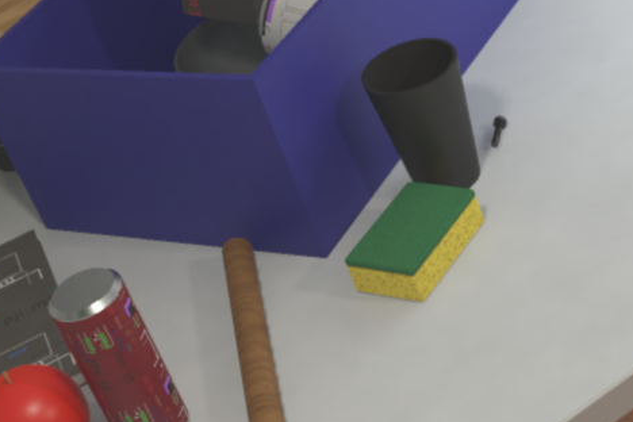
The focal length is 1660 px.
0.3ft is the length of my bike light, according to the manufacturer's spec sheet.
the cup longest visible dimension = 0.4ft.
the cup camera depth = 4.1ft.
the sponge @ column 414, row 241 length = 0.3ft.
